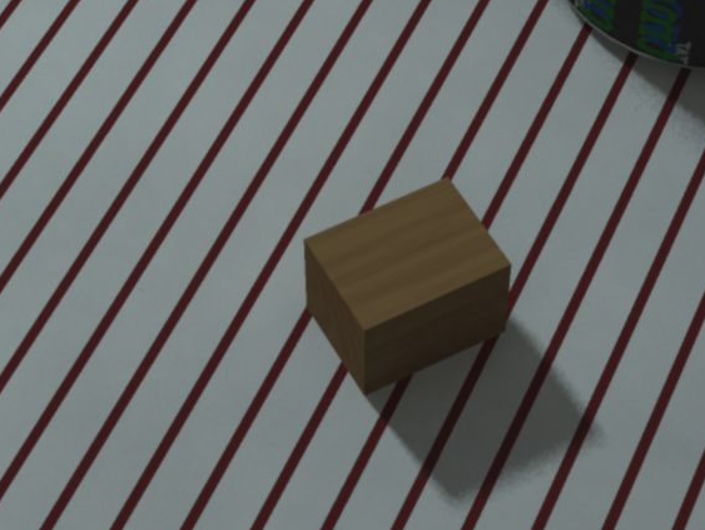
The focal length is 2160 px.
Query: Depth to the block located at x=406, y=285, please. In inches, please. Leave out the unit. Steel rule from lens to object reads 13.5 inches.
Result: 13.5
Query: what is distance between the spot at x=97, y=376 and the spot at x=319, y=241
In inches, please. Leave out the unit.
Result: 1.7
